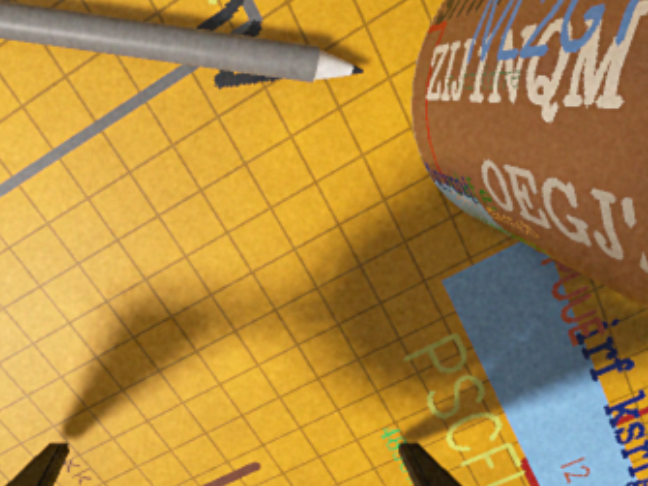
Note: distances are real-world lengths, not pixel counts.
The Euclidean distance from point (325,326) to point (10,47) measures 11 centimetres.
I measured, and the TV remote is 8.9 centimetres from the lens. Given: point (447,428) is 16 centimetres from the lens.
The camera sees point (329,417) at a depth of 15 centimetres.
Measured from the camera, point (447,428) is 16 centimetres away.
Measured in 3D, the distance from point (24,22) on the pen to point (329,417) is 14 centimetres.
